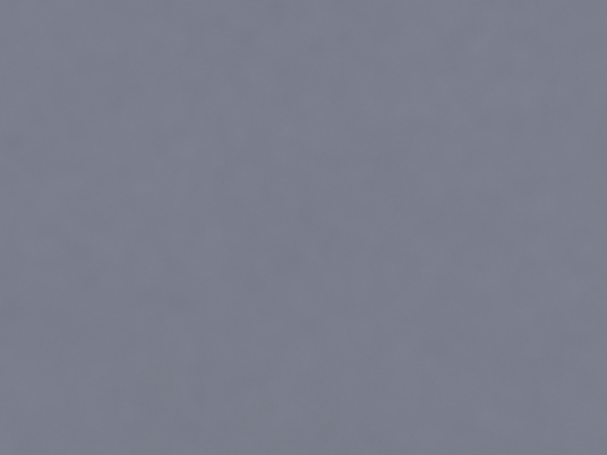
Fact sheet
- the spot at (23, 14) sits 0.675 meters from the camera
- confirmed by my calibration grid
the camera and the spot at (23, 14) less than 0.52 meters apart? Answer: No
